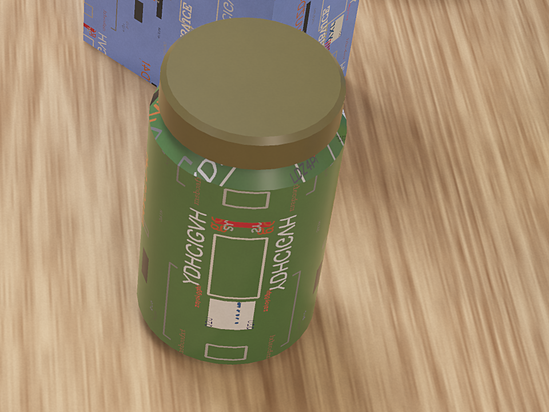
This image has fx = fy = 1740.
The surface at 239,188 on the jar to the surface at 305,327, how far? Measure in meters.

0.097 metres

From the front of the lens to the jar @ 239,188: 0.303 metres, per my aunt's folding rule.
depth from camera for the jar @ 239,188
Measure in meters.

0.303 metres

